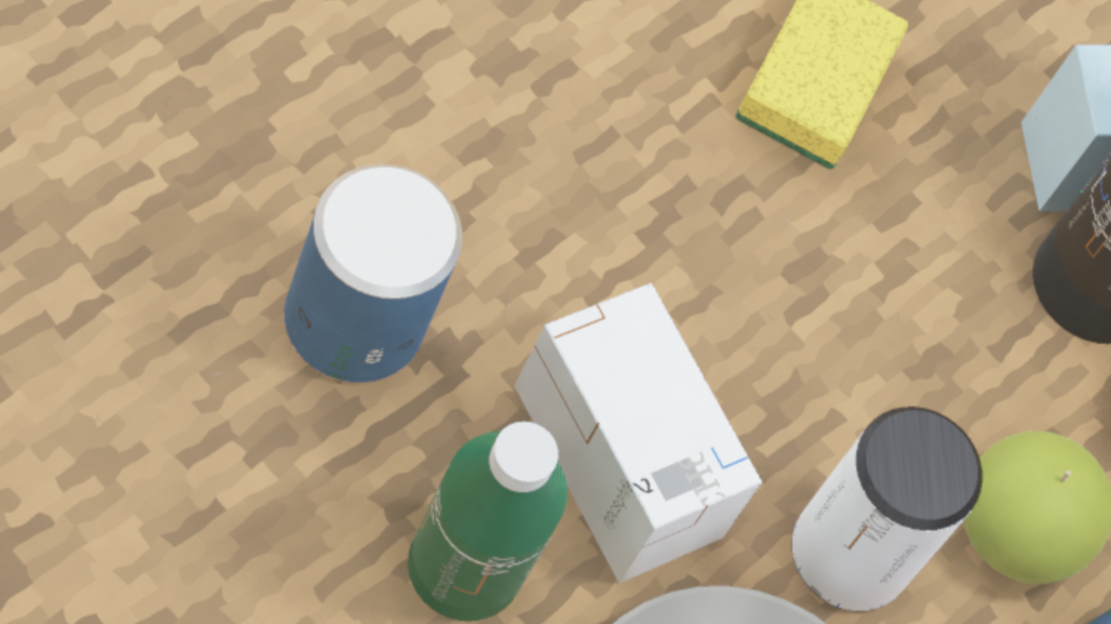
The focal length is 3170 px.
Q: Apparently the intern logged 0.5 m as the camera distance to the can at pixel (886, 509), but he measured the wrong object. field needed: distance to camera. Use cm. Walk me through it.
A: True span ≈ 6.4 cm
Edge pixels: (836, 469), (937, 550)
Apparent span = √((937 - 836)² + (550 - 469)²) = 129 px
Distance from the camera = focal length · true span / apparent span = 3170 · 6.4 / 129 = 157.3 cm
